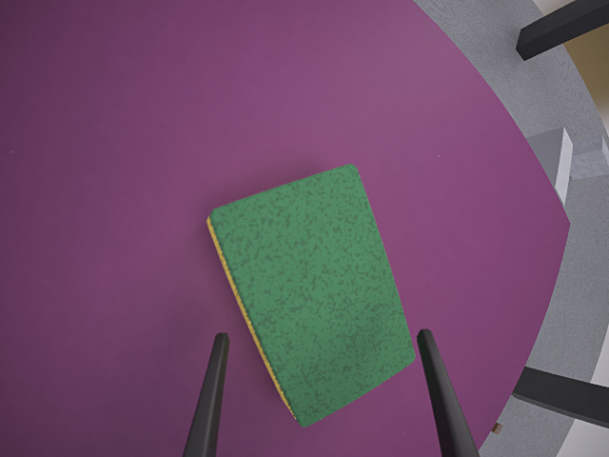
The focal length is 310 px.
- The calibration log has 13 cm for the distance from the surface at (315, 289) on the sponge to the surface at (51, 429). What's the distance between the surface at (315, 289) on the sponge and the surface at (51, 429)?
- 13 cm
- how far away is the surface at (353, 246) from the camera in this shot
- 10.6 cm
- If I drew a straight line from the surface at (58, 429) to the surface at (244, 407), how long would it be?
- 8.5 cm
